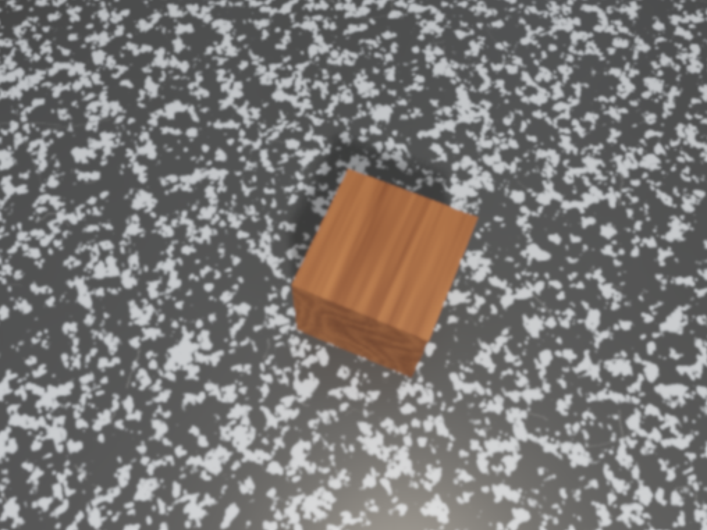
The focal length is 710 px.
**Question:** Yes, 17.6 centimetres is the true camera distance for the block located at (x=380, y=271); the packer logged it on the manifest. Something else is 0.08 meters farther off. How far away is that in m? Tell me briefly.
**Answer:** It works out to 0.256 meters.

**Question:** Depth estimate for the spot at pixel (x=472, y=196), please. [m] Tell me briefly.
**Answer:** The depth of the spot at pixel (x=472, y=196) is 0.226 meters.

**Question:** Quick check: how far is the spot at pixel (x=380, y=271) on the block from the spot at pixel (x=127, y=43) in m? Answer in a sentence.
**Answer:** Measured in 3D, the distance from the spot at pixel (x=380, y=271) on the block to the spot at pixel (x=127, y=43) is 0.135 meters.

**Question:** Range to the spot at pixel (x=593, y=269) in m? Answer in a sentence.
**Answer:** Seen from the camera, the spot at pixel (x=593, y=269) lies at a depth of 0.218 meters.

